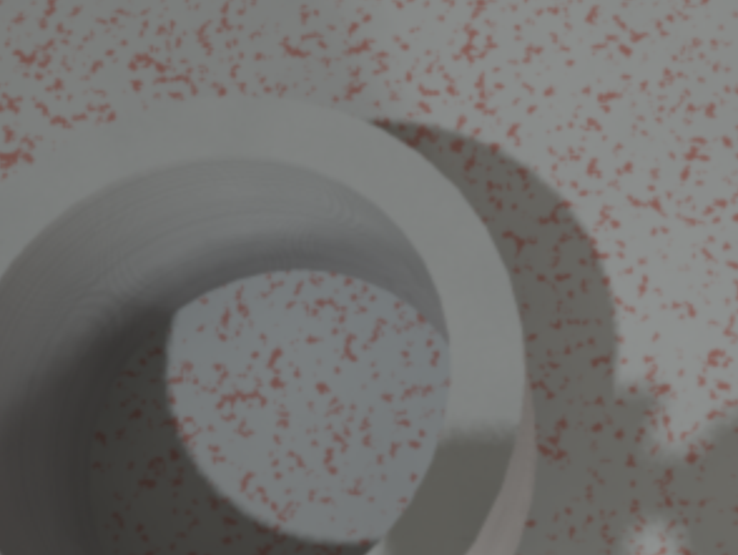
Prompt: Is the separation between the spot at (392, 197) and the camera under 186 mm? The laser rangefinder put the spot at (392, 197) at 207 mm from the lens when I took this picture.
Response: no

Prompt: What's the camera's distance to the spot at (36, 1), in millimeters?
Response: 314 mm

